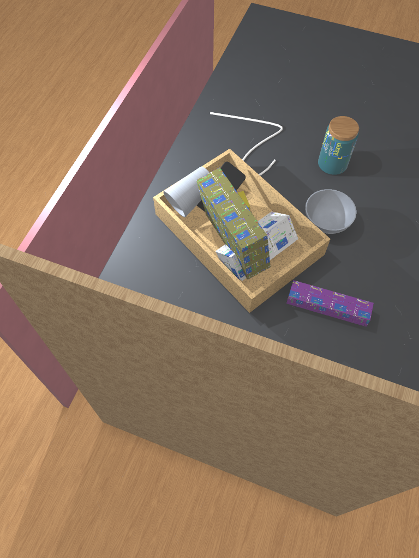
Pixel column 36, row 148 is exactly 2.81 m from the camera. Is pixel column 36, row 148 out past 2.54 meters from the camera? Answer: Yes
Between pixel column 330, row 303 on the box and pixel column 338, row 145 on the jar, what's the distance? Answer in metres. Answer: 0.5 meters
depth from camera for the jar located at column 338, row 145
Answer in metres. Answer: 1.59 meters
